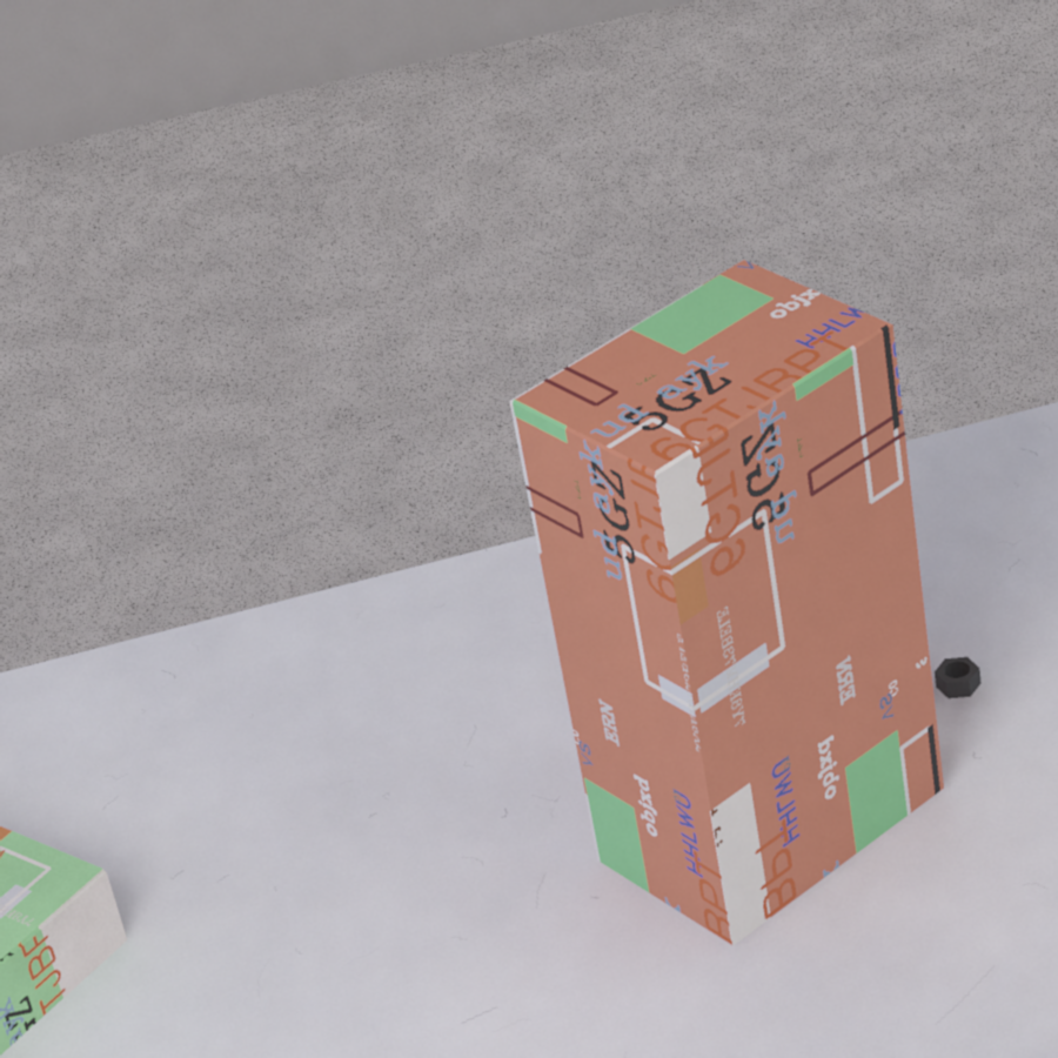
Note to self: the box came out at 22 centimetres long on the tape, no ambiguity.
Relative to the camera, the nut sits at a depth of 128 centimetres.
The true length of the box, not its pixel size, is 22 centimetres.
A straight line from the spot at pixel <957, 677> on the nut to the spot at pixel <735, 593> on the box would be 20 centimetres long.
